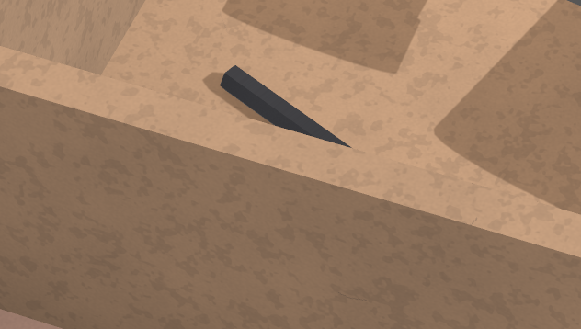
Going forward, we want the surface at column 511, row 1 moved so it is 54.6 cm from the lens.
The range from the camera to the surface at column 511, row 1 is 70.5 cm.
